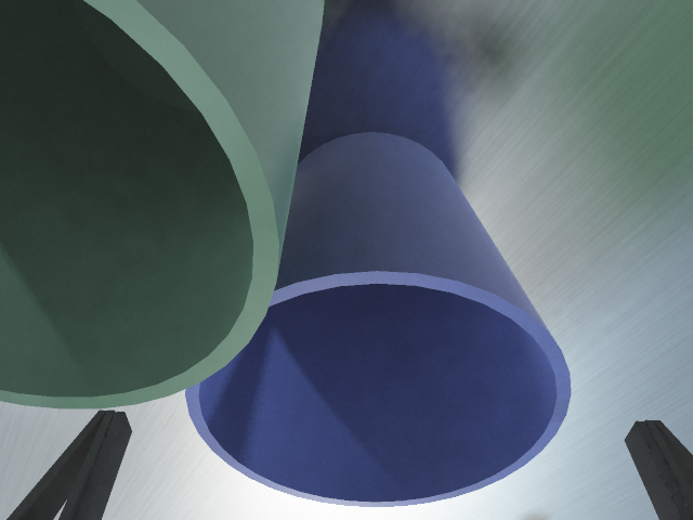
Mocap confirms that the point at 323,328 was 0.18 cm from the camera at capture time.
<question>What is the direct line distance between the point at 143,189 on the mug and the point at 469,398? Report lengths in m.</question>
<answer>0.104 m</answer>
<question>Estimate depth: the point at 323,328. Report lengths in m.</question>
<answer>Roughly 0.184 m. The 0.18 cm figure must have the wrong number or unit.</answer>
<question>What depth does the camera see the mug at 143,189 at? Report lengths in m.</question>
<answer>0.128 m</answer>
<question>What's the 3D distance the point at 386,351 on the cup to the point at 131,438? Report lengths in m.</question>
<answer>0.167 m</answer>
